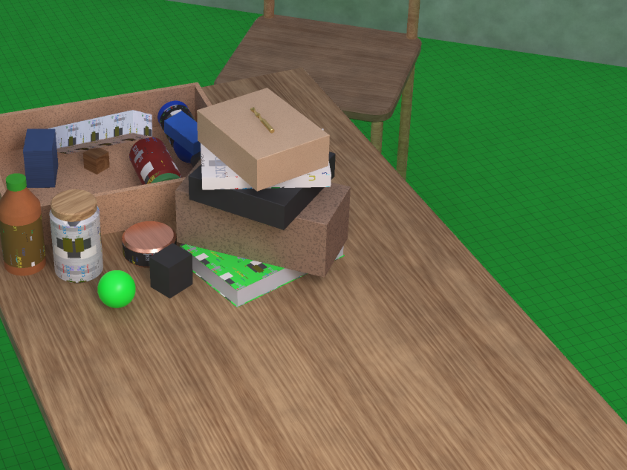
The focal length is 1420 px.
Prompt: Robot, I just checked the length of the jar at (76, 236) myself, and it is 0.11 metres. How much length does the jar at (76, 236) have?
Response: 0.11 metres

